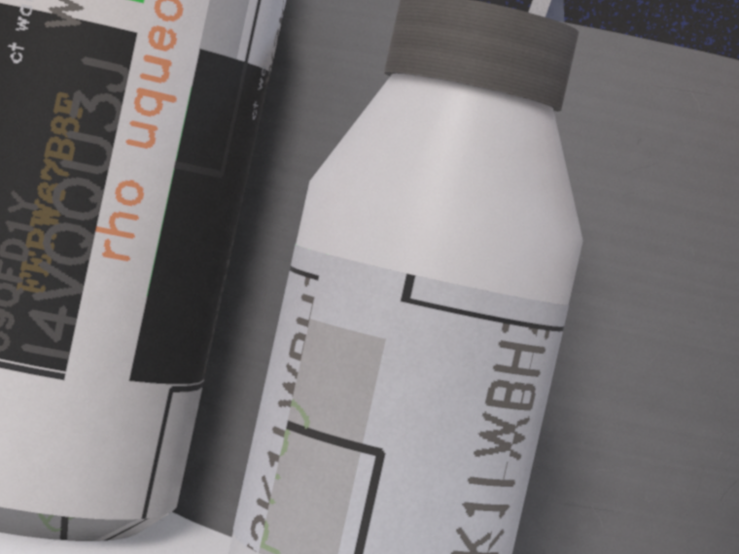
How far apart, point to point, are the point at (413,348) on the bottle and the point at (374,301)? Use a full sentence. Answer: A string stretched from the point at (413,348) on the bottle to the point at (374,301) would measure 0.4 inches.
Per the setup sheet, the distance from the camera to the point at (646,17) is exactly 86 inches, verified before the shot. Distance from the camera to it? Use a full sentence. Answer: The z-distance from the camera to the point at (646,17) is 86 inches.
